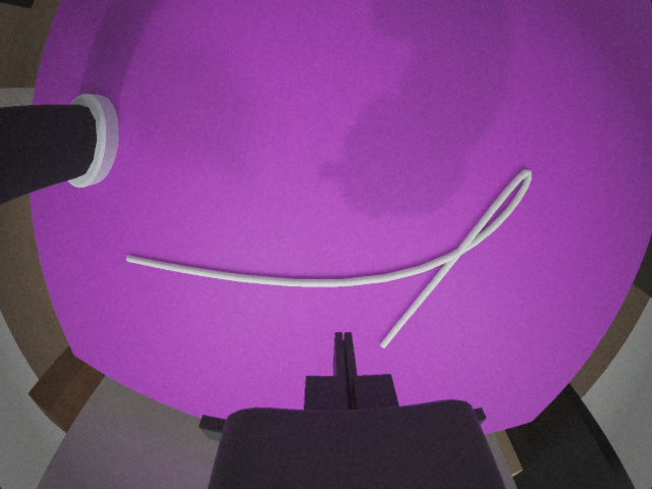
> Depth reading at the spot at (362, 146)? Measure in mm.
168 mm
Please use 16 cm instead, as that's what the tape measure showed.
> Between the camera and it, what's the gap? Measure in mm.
160 mm
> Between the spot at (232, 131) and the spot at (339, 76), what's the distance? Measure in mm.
82 mm
